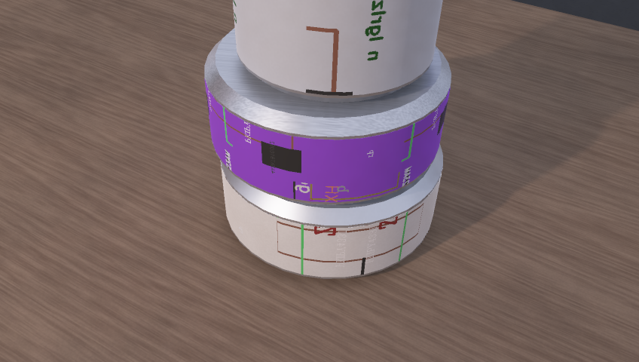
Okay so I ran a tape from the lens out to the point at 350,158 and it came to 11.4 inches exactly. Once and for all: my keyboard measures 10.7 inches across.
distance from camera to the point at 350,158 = 11.4 inches
